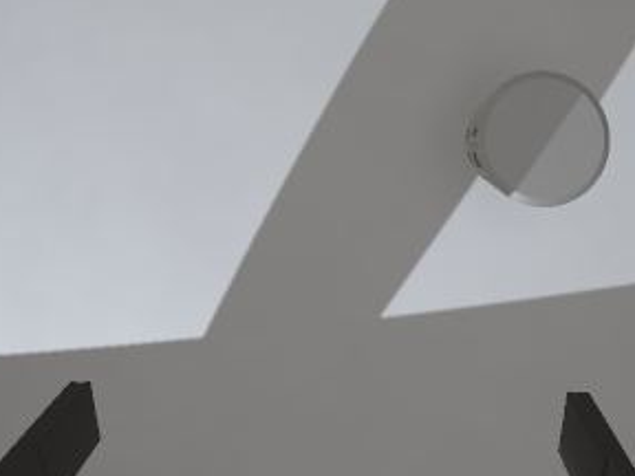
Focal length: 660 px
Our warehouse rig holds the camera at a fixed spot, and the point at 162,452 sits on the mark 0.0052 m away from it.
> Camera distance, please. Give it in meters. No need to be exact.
About 0.49 m, going by the photo. Is 0.0052 m a typo?
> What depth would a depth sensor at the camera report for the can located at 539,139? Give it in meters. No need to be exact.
0.3 m.
